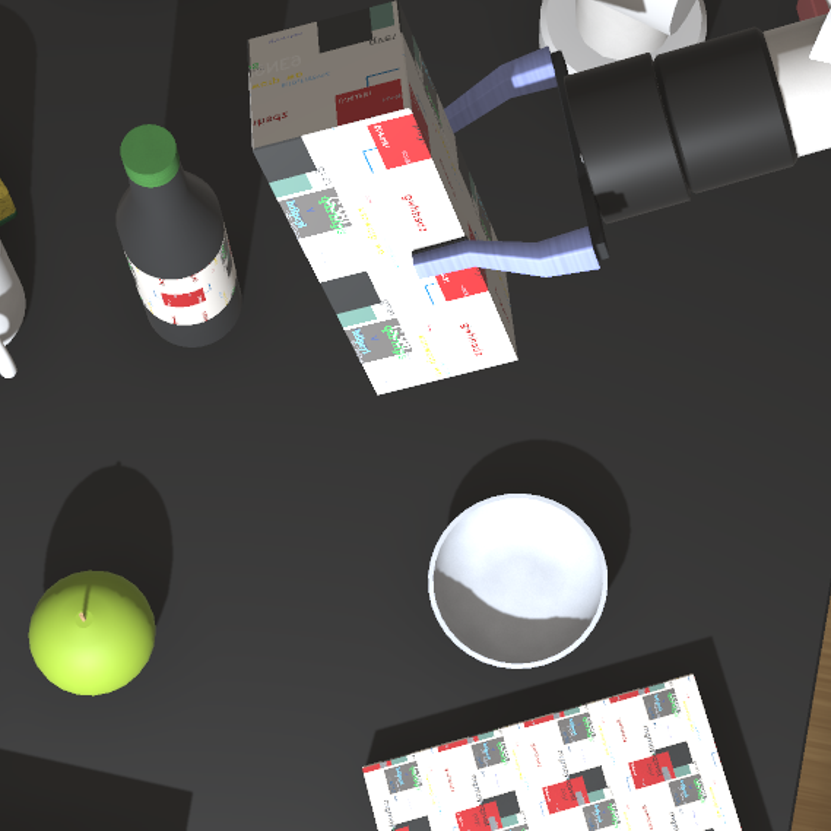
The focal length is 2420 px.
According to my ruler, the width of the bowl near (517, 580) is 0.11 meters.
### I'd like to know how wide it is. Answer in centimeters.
11 cm

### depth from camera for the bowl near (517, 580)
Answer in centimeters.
151.1 cm

